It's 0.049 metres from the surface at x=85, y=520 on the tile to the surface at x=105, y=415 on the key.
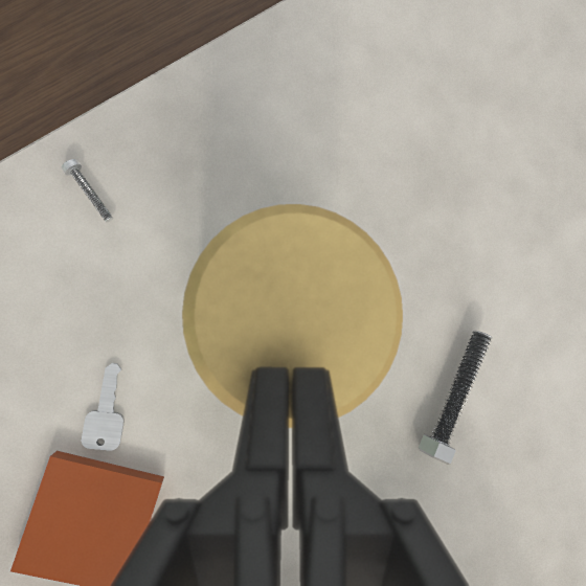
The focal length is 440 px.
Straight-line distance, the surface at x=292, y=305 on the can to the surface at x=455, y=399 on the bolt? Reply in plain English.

Between the surface at x=292, y=305 on the can and the surface at x=455, y=399 on the bolt, the distance is 0.151 metres.

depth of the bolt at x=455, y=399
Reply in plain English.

The depth of the bolt at x=455, y=399 is 0.242 metres.

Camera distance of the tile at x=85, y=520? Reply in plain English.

Measured from the camera, the tile at x=85, y=520 is 0.211 metres away.

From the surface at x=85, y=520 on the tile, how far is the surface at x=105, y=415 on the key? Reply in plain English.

The segment joining the surface at x=85, y=520 on the tile and the surface at x=105, y=415 on the key has a length of 0.049 metres.

